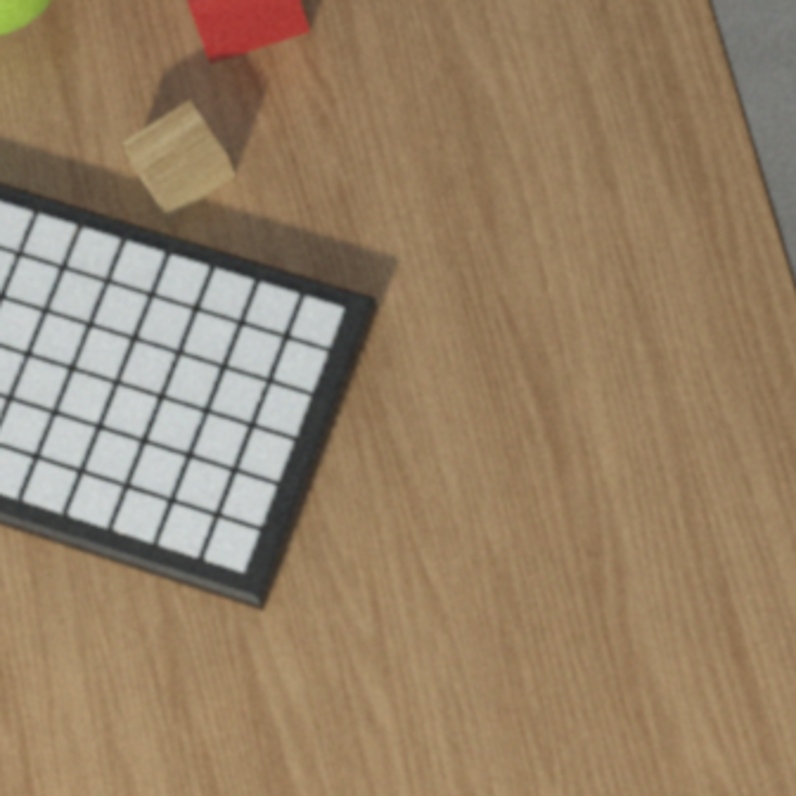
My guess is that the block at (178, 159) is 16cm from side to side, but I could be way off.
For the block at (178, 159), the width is 3cm.
